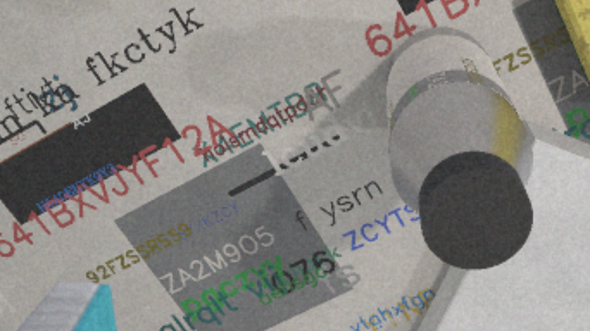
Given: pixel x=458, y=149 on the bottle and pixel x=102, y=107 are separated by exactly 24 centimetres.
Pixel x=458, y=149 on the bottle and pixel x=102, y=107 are 24 centimetres apart.
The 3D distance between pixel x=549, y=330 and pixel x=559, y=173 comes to 9.9 centimetres.
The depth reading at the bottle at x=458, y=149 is 28.6 centimetres.
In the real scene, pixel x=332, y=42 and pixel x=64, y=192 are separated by 18.1 centimetres, point to point.
